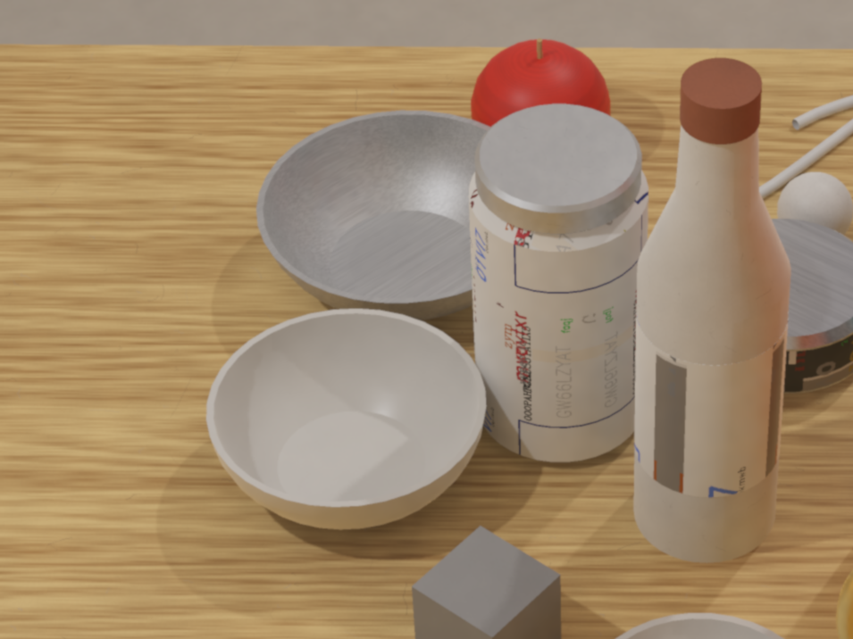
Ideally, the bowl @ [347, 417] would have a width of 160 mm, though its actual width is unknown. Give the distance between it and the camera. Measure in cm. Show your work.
Physical size ≈ 11.6 cm
Edges: (206, 419), (483, 419)
Apparent size = 483 − 206 = 277 px
Focal length ≈ 2900 px
Distance = focal length × physical size / apparent size = 2900 × 11.6 / 277 = 121.4 cm
